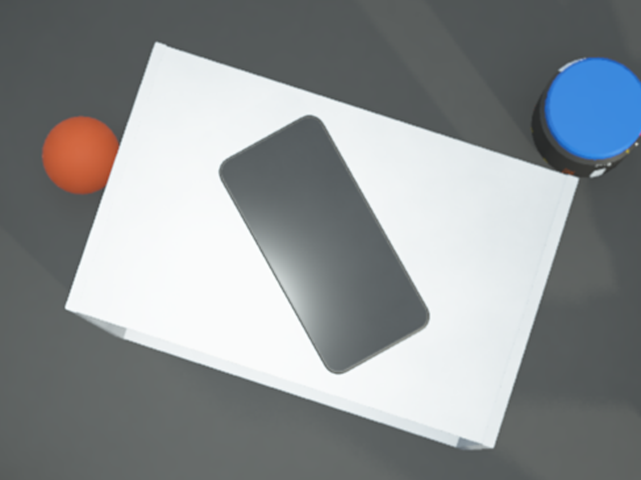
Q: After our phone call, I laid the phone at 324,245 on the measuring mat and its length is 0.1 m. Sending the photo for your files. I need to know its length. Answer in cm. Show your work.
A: Physical size ≈ 10.0 cm, as given
No estimate is needed, so the answer is 10.0 cm.
